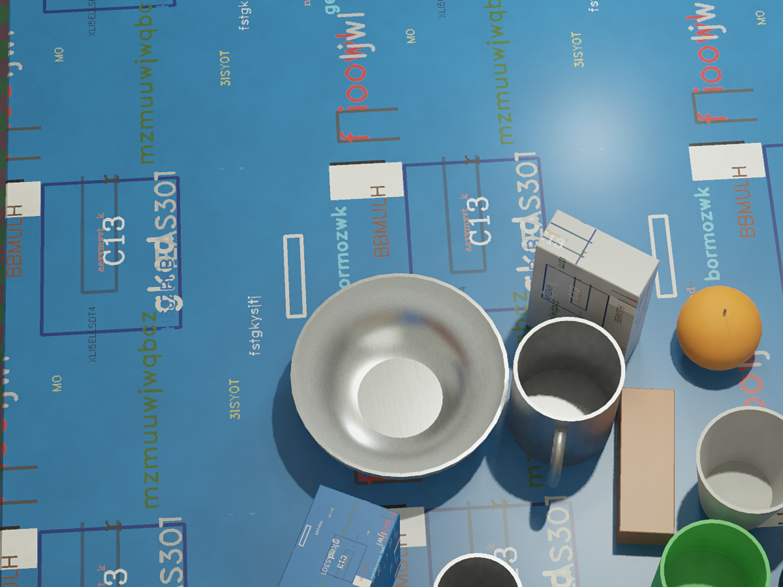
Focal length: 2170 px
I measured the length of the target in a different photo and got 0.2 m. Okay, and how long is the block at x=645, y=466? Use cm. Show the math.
Depth ~ 182.7 cm
Endpoints: (645, 389), (645, 543)
Apparent size = 543 - 389 = 154 px
Actual size = depth * apparent size / focal length = 182.7 * 154 / 2170 = 13.0 cm
